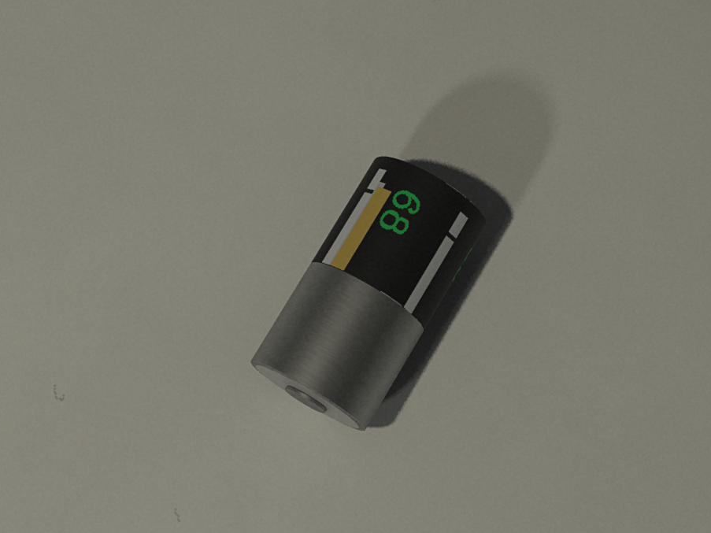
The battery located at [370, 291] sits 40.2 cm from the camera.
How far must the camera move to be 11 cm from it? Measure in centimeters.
29.2 cm

